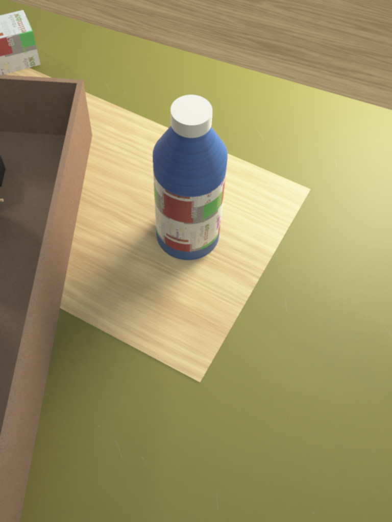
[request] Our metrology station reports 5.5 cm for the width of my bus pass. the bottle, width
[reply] 5.7 cm
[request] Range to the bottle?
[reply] 47.3 cm
